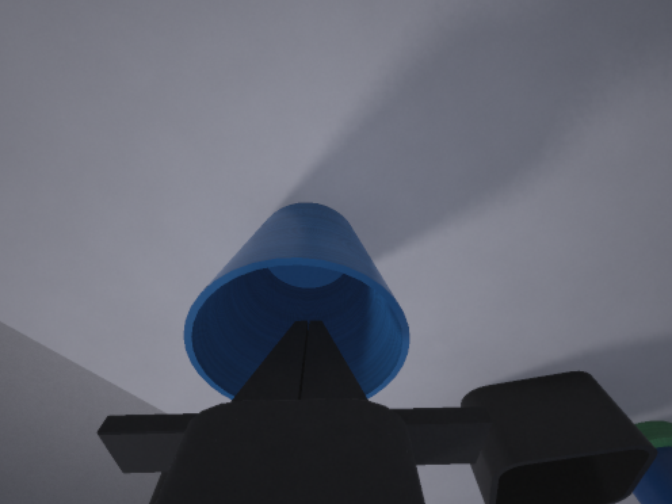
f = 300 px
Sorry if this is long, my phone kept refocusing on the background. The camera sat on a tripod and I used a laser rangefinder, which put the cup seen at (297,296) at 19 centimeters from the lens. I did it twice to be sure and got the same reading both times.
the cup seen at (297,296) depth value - 19 centimeters
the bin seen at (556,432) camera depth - 22 centimeters
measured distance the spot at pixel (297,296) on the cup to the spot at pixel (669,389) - 35 centimeters
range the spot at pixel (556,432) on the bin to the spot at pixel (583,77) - 23 centimeters
